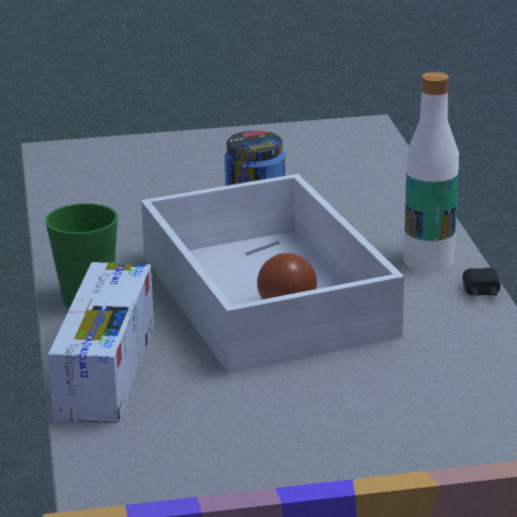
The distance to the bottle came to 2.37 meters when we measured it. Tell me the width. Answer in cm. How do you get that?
Distance ≈ 237.0 cm (from the question)
Edge pixels: (406, 171), (457, 172)
Apparent size = √((457 - 406)² + (172 - 171)²) = 51 px
Focal length ≈ 1600 px
True size = distance · apparent size / focal length = 237.0 · 51 / 1600 = 7.6 cm
